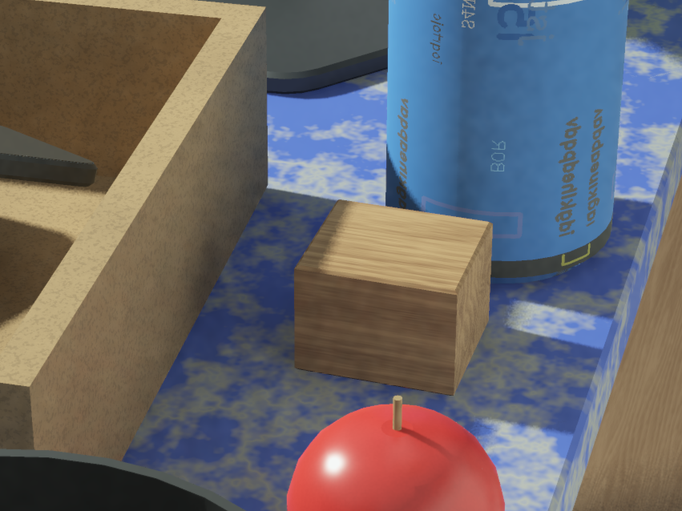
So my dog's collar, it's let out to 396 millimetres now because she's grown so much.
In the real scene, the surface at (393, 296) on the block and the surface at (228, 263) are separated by 105 millimetres, point to point.
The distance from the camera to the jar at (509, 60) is 754 millimetres.
